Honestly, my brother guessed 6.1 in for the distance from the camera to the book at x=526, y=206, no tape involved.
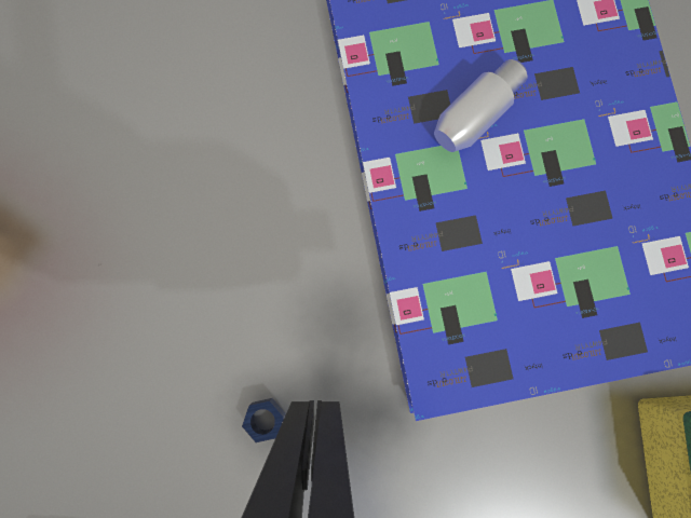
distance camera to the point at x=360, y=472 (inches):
8.5
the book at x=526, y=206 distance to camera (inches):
8.3
